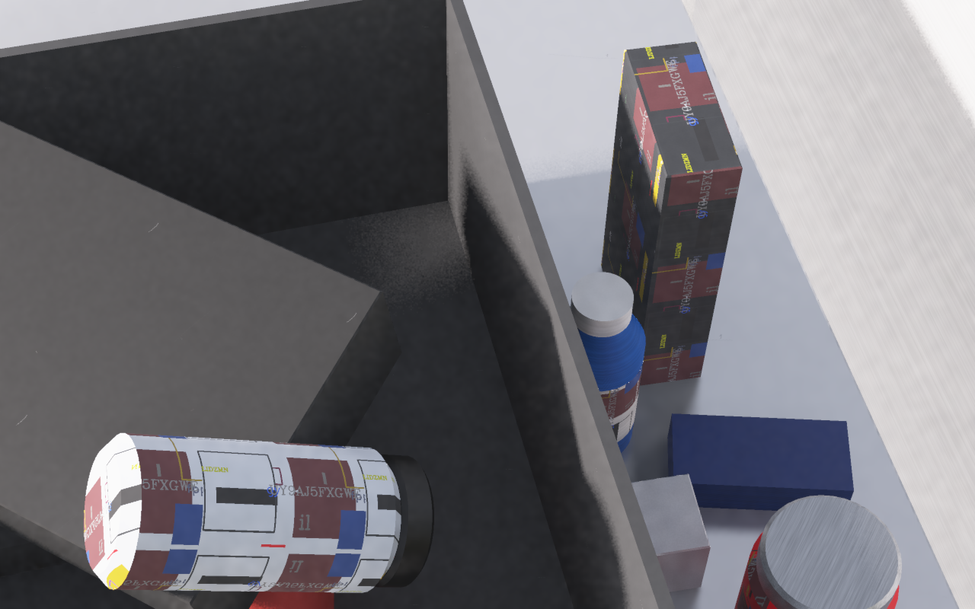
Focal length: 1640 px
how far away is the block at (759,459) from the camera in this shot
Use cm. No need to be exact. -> approx. 84 centimeters
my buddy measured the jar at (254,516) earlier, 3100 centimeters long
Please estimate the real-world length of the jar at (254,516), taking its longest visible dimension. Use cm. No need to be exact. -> That 3100 centimeters doesn't fit this picture. I'd estimate 14 centimeters.
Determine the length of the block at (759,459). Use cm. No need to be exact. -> approx. 9 centimeters
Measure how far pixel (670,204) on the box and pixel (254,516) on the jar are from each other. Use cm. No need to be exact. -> approx. 26 centimeters
